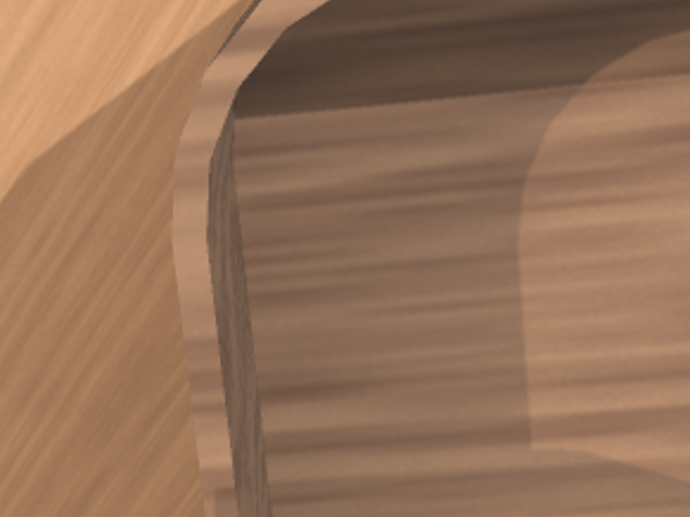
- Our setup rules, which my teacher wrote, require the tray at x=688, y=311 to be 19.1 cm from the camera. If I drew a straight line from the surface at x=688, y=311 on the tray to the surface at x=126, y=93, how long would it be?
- 7.2 cm
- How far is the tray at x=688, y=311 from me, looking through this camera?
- 20.8 cm
